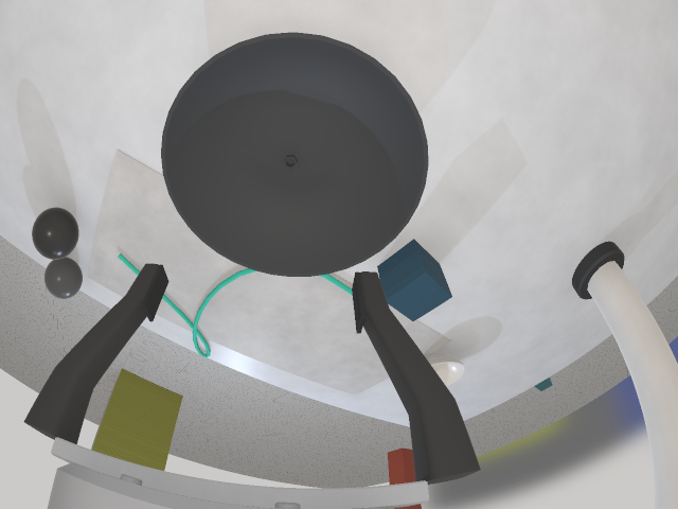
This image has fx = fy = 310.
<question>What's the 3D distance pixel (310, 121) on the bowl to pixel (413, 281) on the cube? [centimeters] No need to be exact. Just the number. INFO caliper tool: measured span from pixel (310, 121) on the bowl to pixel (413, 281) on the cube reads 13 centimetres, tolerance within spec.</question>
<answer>13</answer>
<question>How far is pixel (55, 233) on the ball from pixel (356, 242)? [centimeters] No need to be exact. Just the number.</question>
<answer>24</answer>
